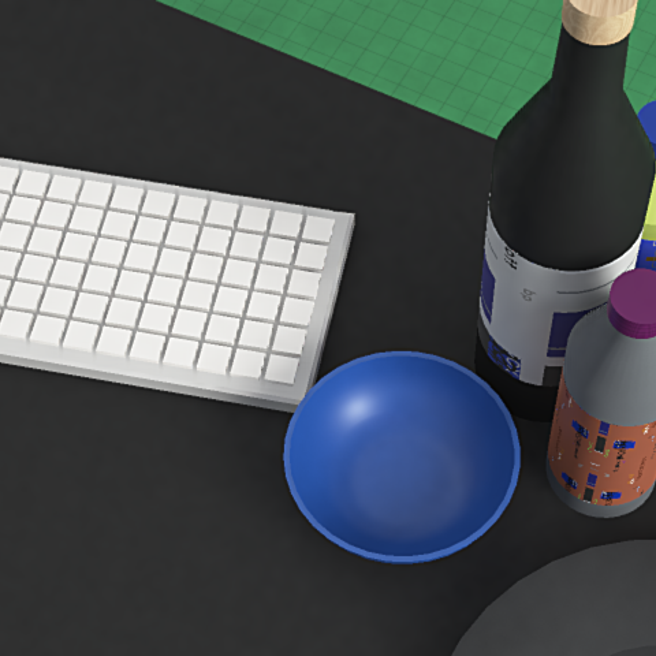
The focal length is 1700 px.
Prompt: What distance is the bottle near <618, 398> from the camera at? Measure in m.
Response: 0.795 metres.

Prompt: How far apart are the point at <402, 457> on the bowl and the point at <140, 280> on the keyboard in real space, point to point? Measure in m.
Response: 0.181 metres.

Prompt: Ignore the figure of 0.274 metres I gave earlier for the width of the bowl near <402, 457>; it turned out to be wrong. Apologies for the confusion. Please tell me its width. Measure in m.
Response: 0.121 metres.

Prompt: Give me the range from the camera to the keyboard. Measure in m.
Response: 0.957 metres.

